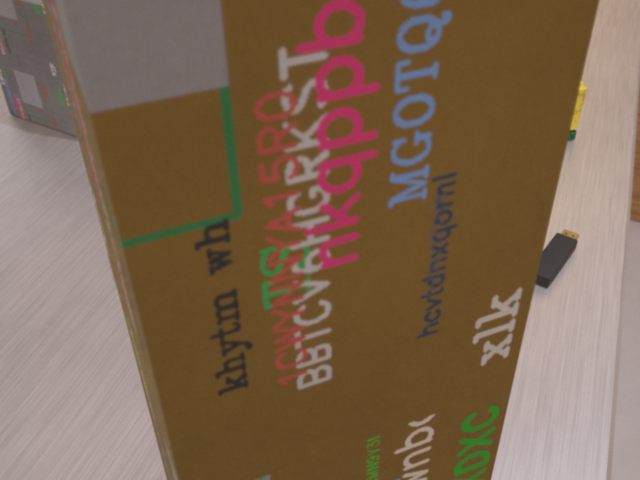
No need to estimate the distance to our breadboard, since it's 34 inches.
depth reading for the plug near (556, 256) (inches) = 13.9
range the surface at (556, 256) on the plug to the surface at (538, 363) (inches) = 2.5
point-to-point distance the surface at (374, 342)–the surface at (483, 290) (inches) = 0.9
